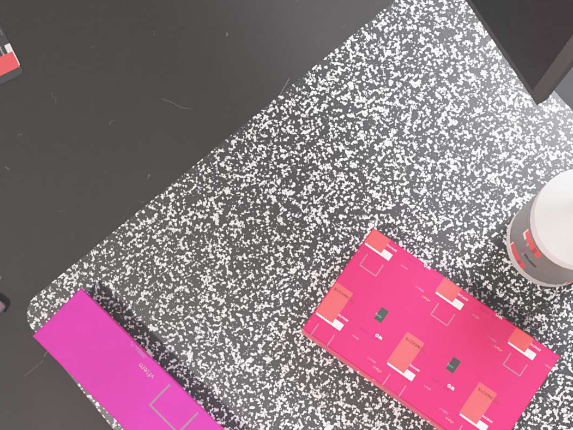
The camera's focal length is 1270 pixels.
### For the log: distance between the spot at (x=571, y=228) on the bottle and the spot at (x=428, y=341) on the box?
142 millimeters

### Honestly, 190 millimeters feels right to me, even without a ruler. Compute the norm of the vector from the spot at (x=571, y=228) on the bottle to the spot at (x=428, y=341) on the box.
142 millimeters

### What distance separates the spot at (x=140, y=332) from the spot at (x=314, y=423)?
146 millimeters

